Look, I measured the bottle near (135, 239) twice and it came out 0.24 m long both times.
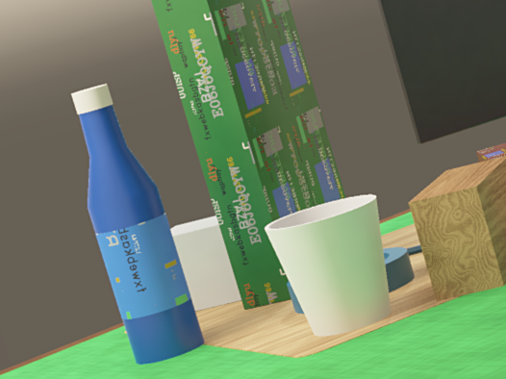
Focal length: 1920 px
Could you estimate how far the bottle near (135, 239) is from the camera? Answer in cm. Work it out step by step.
True size = 24.0 cm (from the question)
Endpoints: (89, 89), (171, 356)
Size in the image = sqrt((171 - 89)**2 + (356 - 89)**2) = 279 px
Depth = focal length * true size / size in the image = 1920 * 24.0 / 279 = 165.2 cm
